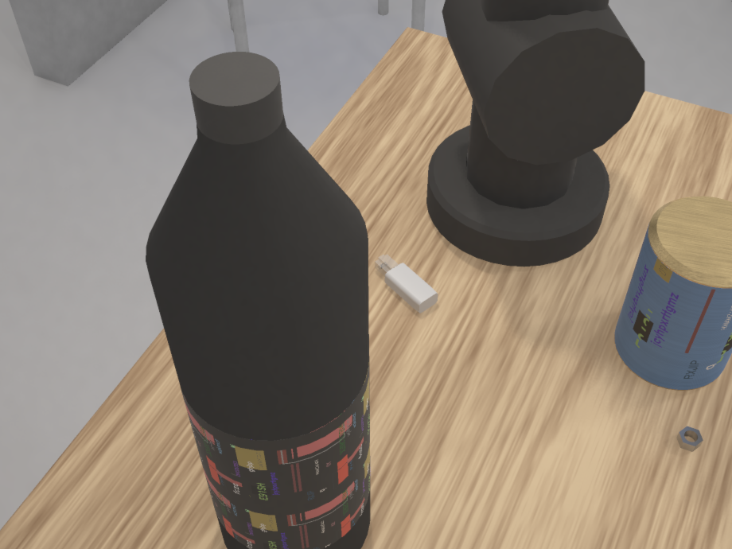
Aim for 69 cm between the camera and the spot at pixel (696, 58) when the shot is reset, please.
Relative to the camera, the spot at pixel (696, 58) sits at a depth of 223 cm.
